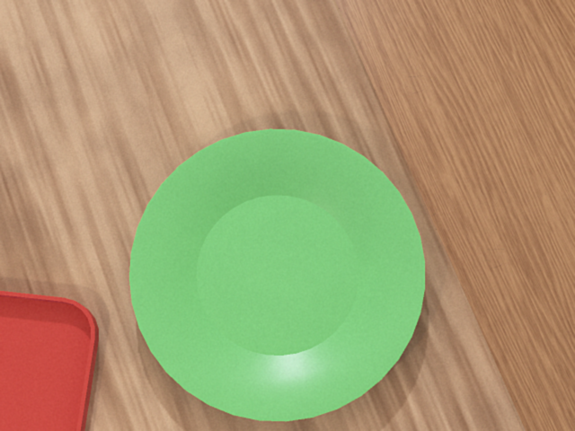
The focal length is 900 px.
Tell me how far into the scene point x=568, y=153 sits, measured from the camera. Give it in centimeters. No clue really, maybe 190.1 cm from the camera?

I'd estimate 147.4 cm.

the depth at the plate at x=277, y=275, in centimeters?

It's about 50.8 cm away.

